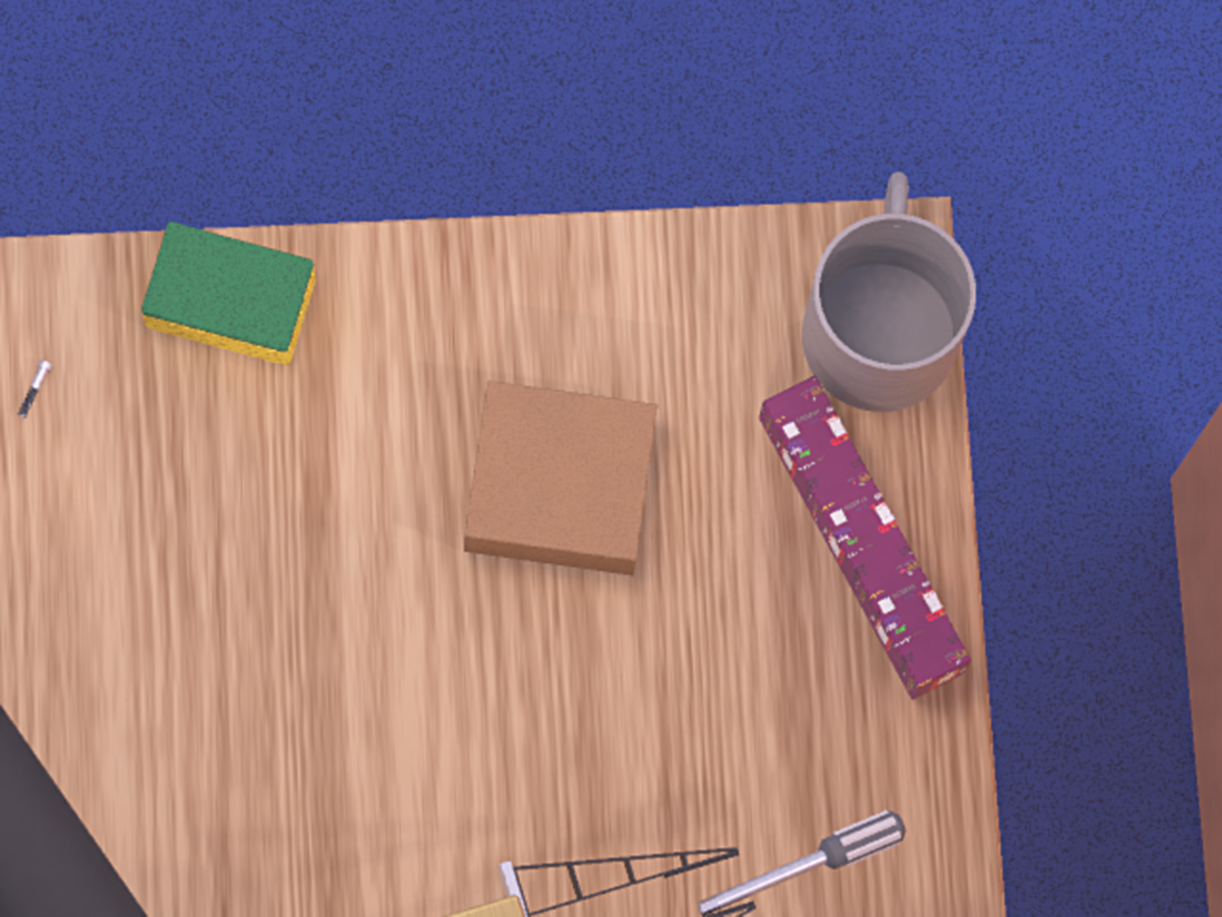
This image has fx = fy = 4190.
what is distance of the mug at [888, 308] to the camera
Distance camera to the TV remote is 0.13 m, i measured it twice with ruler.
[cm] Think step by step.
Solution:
True span ≈ 11.7 cm
Opposite edges: (822, 383), (953, 239)
Span in the image = √((953 − 822)² + (383 − 239)²) = 195 px
Distance from the camera = focal length × true span / span in the image = 4190 × 11.7 / 195 = 251.4 cm
